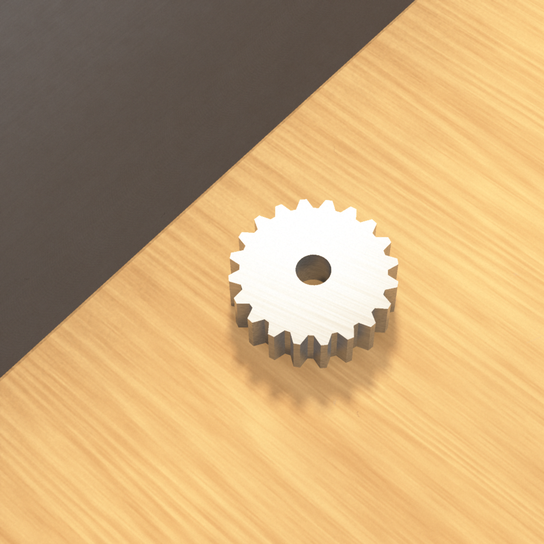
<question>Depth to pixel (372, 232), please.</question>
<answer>41.3 centimetres</answer>
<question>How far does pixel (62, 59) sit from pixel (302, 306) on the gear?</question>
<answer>25.8 centimetres</answer>
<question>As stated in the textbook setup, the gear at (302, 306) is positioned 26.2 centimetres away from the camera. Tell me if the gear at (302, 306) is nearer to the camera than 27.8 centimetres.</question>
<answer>Yes</answer>
